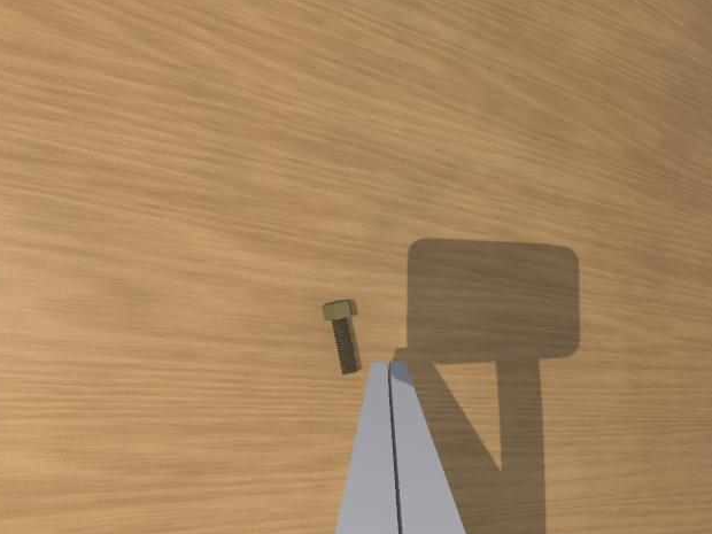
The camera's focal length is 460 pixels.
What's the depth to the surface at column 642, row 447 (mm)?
230 mm

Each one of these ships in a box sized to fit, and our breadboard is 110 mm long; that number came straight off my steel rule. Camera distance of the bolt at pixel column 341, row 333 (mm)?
160 mm

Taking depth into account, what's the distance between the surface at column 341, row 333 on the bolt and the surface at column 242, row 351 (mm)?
34 mm

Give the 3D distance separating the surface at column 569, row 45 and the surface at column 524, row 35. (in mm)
29 mm

